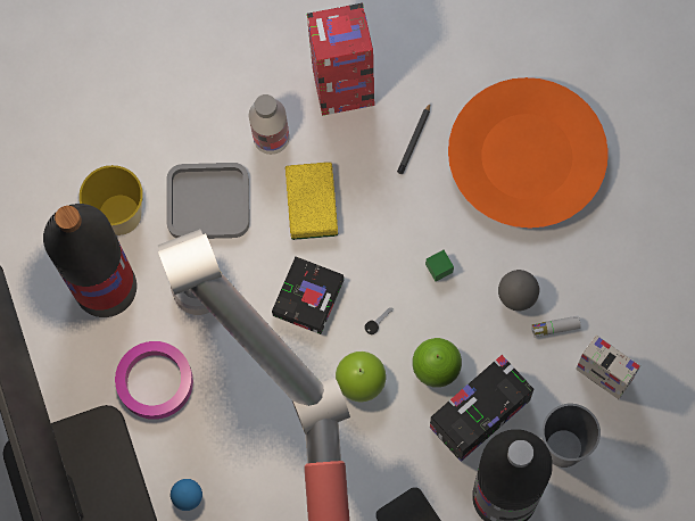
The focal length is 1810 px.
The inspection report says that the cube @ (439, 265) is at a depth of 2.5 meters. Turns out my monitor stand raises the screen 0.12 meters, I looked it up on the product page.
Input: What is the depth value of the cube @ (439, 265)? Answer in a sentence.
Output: The answer is 2.5 meters.
